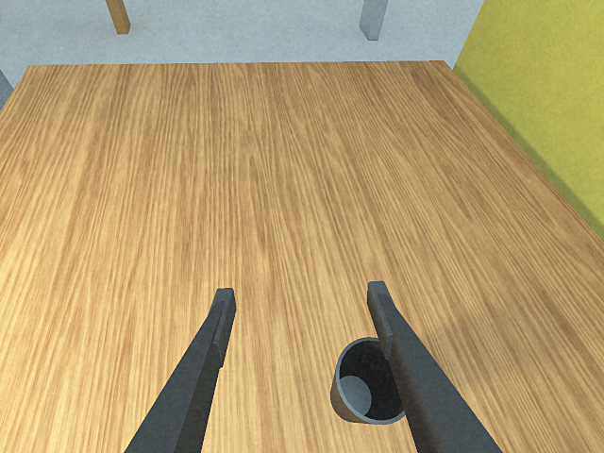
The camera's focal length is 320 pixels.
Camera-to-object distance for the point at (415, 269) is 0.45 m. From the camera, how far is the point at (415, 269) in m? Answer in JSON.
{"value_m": 0.45}
